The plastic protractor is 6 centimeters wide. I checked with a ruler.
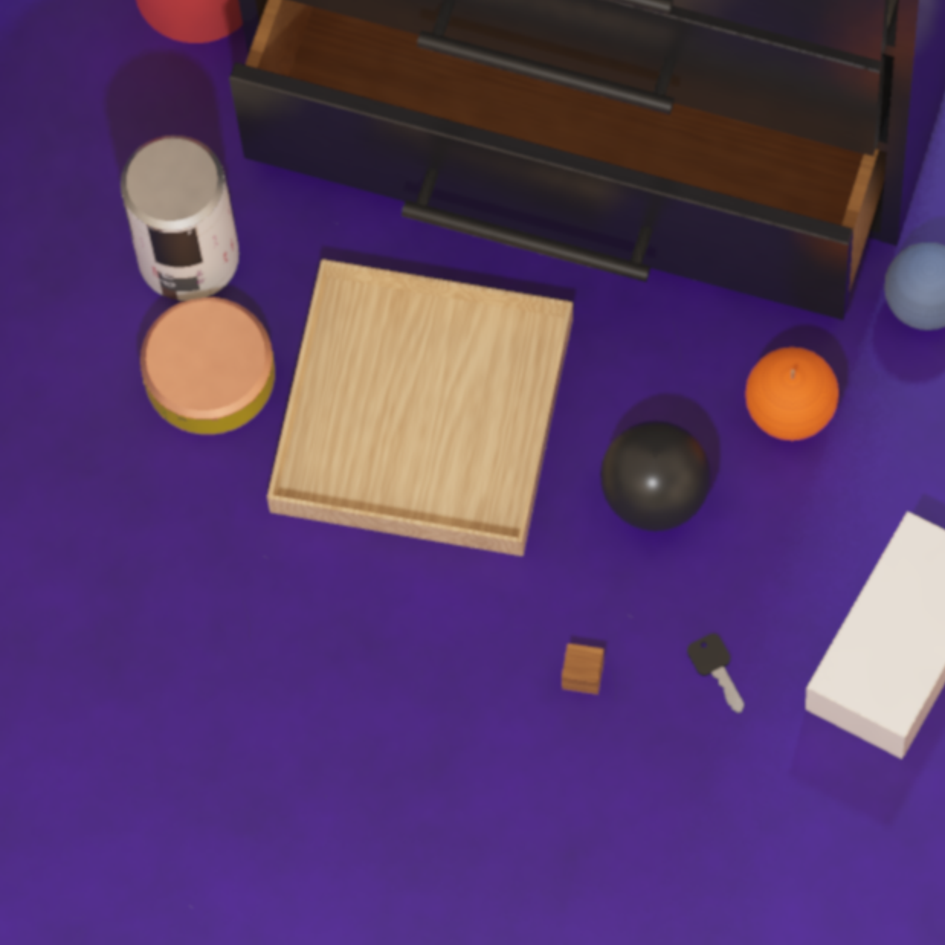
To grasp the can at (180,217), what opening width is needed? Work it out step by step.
Depth ≈ 341.4 cm
Edges: (130, 227), (230, 207)
Size in the image = √((230 − 130)² + (227 − 207)²) = 102 px
Focal length ≈ 5360 px
Actual size = depth × size in the image / focal length = 341.4 × 102 / 5360 = 6.5 cm
